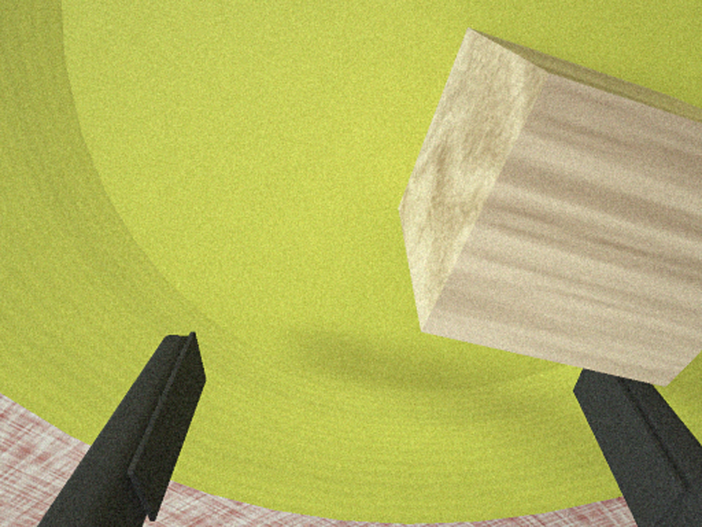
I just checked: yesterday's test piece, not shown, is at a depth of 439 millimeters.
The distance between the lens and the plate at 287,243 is 106 millimeters.
